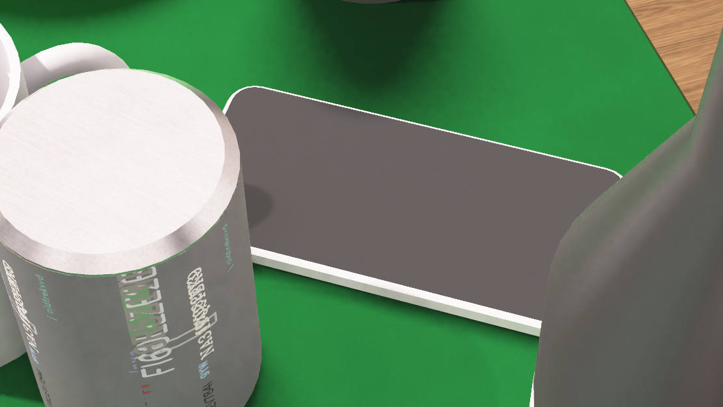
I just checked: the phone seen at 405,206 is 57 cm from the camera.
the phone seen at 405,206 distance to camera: 57 cm.
